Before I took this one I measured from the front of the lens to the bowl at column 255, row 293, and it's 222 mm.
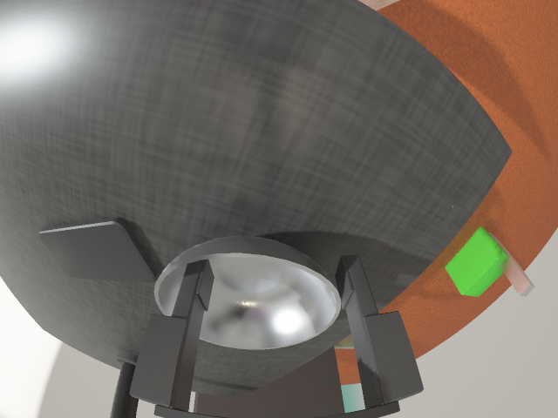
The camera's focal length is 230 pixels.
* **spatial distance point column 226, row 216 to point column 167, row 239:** 64 mm
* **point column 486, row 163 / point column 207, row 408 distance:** 1544 mm
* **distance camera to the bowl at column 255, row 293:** 222 mm
